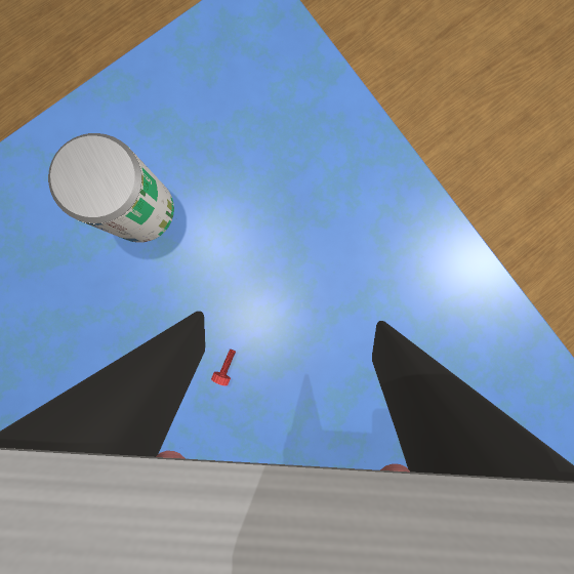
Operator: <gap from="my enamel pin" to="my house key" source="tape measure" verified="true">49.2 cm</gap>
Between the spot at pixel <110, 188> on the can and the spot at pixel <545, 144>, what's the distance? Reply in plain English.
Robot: From the spot at pixel <110, 188> on the can to the spot at pixel <545, 144> it is 158.1 cm.
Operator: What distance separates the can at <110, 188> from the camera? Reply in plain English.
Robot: The distance between the lens and the can at <110, 188> is 29 cm.
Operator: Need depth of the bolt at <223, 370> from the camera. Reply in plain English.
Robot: The range from the camera to the bolt at <223, 370> is 38.7 cm.
